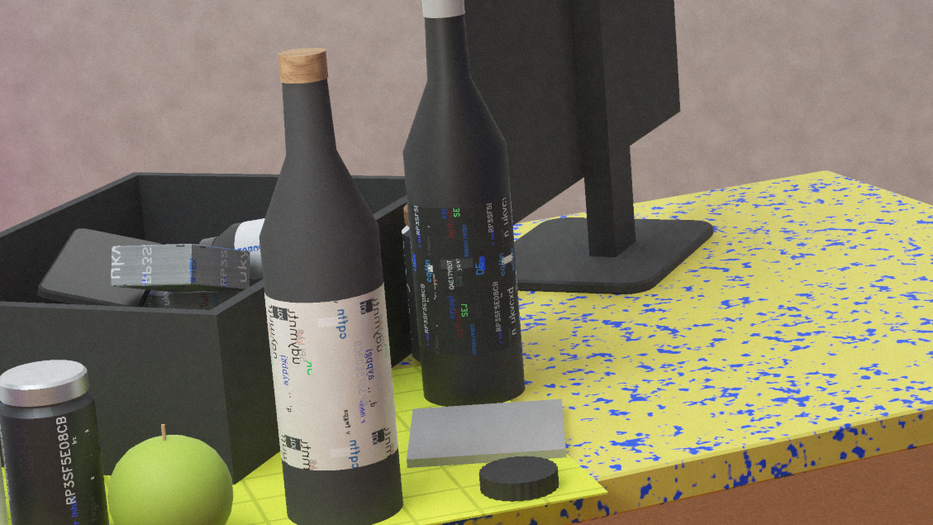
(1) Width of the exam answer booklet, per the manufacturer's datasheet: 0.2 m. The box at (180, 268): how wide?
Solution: Approximately 0.03 m.
